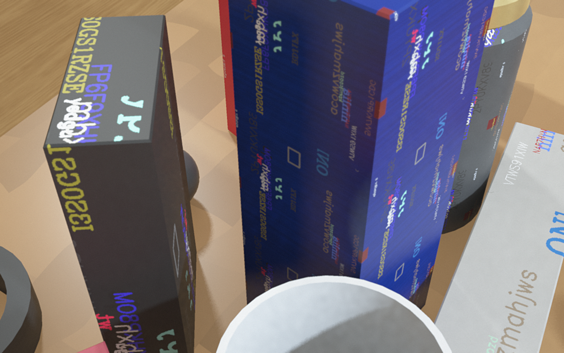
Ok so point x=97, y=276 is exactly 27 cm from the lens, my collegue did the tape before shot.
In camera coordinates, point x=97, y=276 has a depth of 27 cm.
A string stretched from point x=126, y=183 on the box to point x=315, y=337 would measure 10.7 cm.
